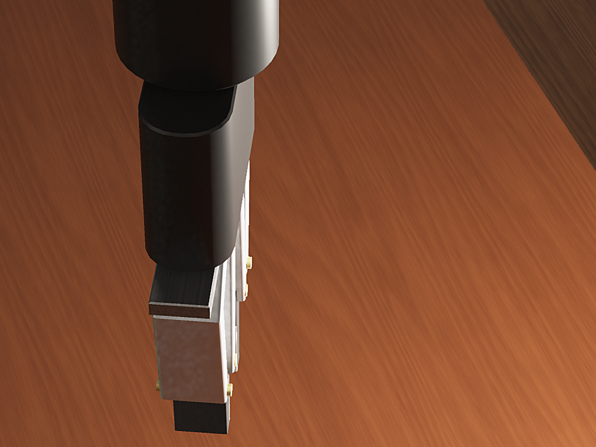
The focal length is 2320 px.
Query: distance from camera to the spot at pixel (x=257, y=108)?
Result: around 1.582 metres
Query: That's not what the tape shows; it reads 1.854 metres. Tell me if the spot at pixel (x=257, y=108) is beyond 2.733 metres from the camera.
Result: no
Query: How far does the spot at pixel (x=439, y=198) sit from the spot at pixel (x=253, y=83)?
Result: around 0.838 metres
